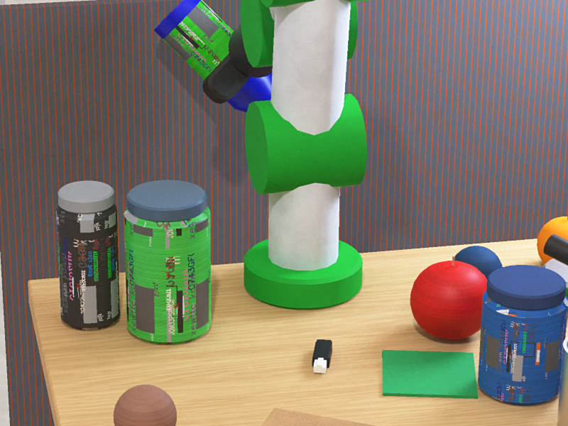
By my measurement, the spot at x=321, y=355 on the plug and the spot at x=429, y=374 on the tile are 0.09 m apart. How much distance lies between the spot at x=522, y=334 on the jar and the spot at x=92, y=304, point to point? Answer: approximately 0.37 m
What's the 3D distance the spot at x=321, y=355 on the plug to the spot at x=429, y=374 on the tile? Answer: 0.09 m
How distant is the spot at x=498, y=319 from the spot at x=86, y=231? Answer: approximately 0.35 m
